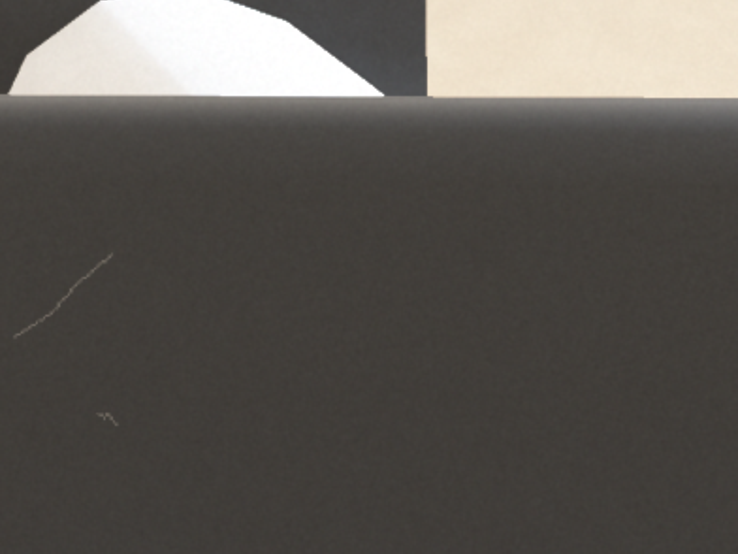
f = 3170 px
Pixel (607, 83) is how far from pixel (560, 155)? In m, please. 2.57
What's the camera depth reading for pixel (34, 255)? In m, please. 0.284
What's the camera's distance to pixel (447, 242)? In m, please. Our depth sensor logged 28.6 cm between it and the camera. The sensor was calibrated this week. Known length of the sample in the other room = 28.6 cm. 0.286
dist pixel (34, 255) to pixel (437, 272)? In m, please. 0.036
